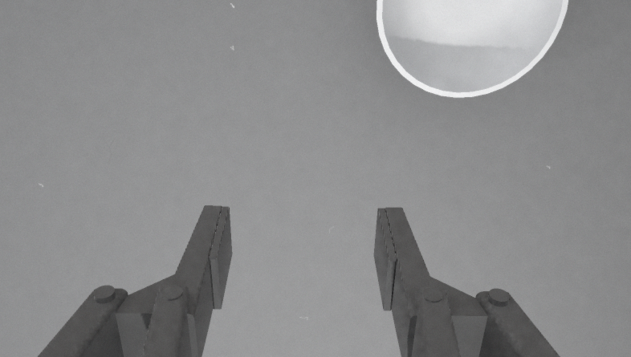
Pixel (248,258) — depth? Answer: 40.5 cm
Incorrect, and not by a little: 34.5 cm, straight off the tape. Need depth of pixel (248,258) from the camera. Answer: 34.5 cm
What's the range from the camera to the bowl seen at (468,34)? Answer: 27.8 cm
